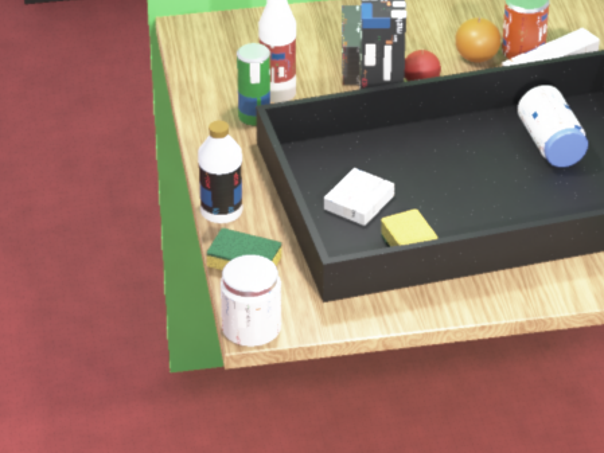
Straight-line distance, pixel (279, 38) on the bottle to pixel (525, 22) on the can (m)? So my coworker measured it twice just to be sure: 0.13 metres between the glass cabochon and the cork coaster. 0.43 metres
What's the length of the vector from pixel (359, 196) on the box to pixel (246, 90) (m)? 0.28 metres
